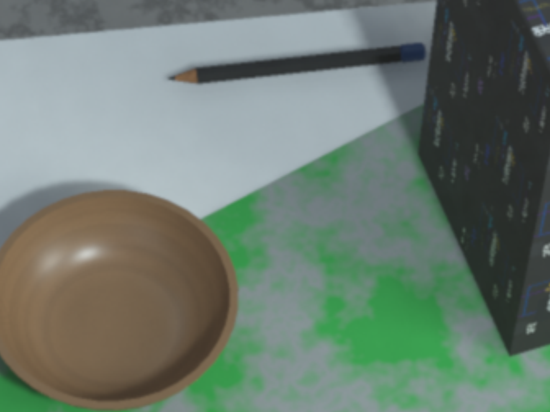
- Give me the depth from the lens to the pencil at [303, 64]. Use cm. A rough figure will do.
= 95
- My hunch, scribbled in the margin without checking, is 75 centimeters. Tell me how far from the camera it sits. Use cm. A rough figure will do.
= 95
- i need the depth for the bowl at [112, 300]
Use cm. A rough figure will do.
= 90
